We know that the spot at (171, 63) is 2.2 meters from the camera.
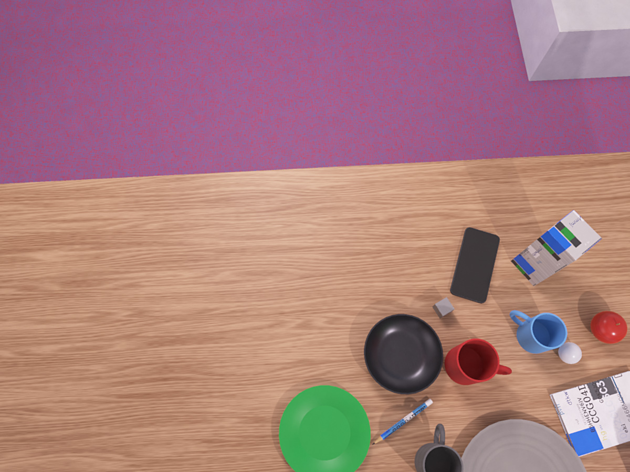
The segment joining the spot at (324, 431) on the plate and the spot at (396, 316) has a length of 0.27 meters.
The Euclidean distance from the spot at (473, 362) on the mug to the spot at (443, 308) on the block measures 0.127 meters.
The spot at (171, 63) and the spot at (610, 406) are 1.967 meters apart.
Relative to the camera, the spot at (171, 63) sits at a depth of 2.2 meters.
